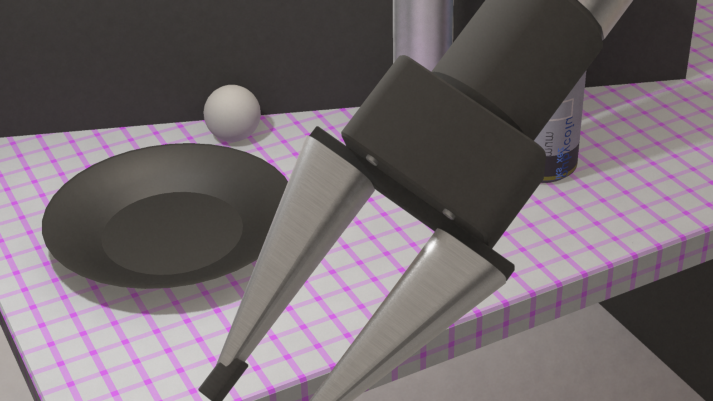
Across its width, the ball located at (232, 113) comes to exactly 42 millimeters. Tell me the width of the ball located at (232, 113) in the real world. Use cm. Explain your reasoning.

Real size = 4.2 cm (given)
So the width is 4.2 cm.
